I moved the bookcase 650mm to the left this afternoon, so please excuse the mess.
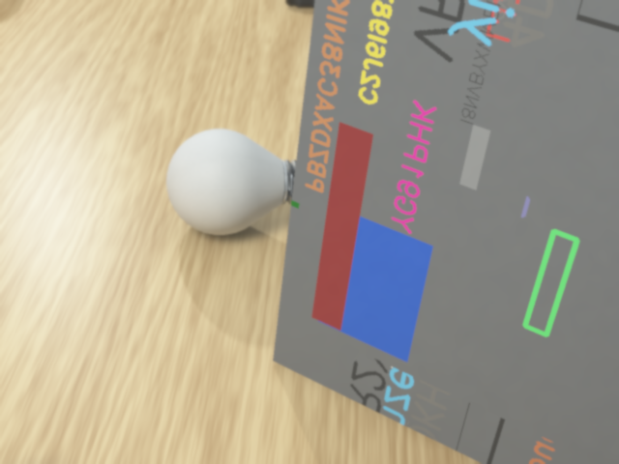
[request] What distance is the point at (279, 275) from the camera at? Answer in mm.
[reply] 276mm.
